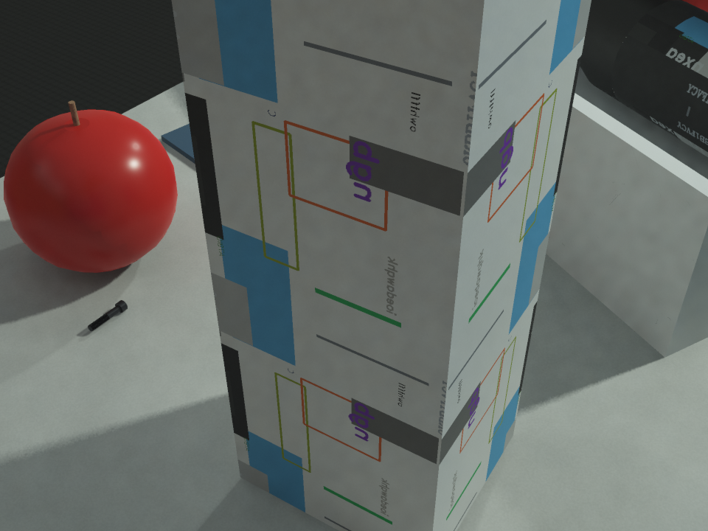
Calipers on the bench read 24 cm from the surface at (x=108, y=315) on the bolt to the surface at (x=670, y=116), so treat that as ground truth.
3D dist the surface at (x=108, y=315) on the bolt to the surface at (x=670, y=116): 24 cm
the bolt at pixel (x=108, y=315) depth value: 29.7 cm
